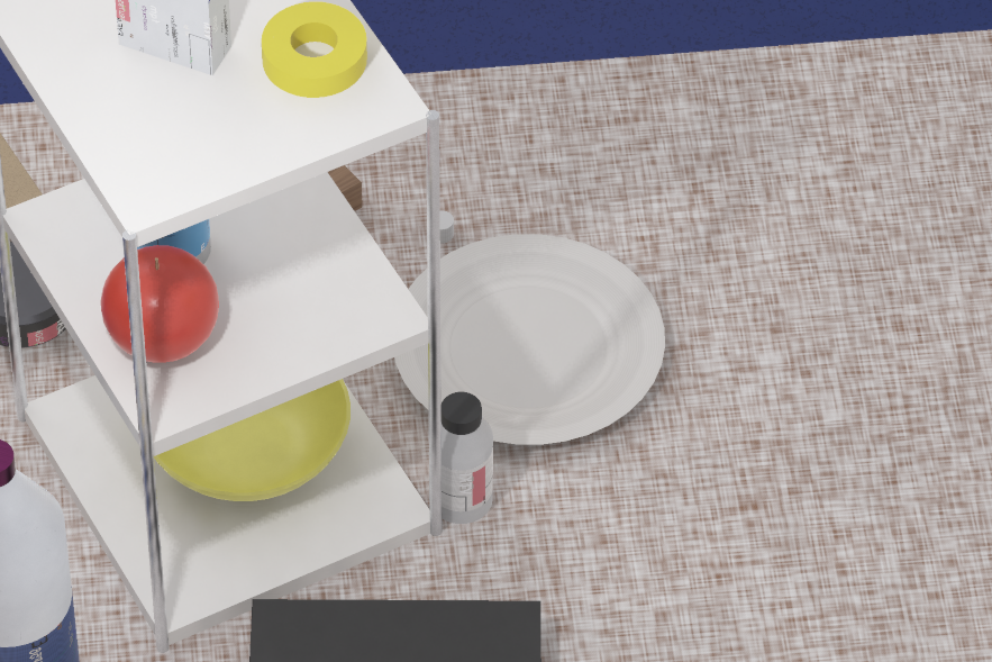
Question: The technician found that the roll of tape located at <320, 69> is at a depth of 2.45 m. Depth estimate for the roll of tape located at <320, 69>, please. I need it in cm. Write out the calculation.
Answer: Depth = 245.0 cm (as stated)
So the depth is 245.0 cm.
